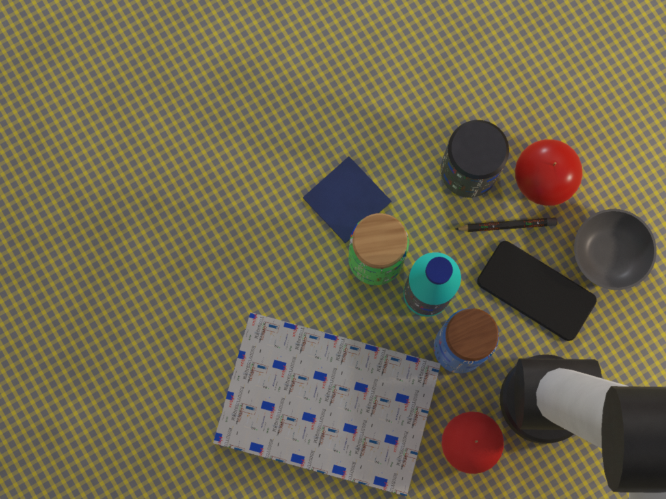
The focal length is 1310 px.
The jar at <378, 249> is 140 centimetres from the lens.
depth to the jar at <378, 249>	140 centimetres
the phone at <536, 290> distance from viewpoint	151 centimetres
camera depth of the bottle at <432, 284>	137 centimetres
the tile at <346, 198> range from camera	153 centimetres
